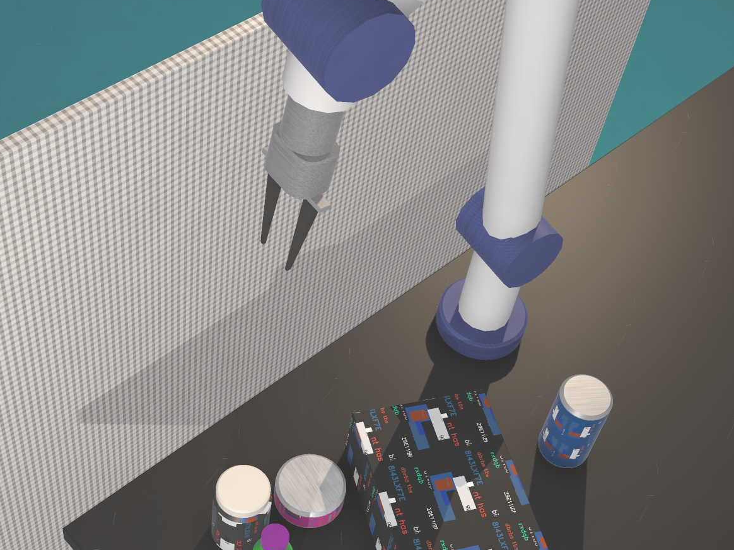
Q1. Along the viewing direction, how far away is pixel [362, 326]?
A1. Roughly 1.68 m

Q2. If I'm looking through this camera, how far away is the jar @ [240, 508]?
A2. Roughly 1.37 m

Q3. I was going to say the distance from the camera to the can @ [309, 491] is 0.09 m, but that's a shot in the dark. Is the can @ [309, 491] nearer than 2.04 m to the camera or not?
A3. Yes

